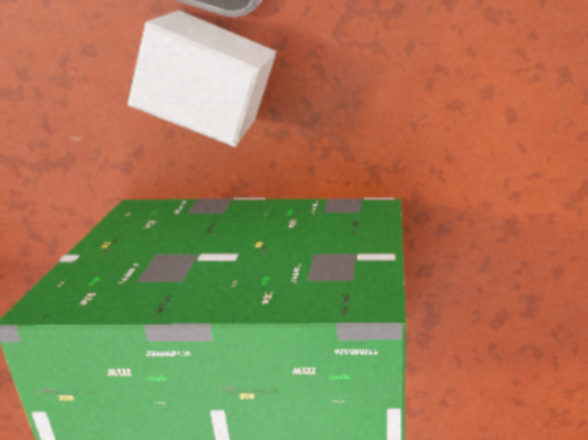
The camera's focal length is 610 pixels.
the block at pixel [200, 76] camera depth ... 195 mm
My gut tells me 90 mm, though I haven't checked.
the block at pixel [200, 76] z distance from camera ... 195 mm
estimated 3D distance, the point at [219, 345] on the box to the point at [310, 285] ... 31 mm
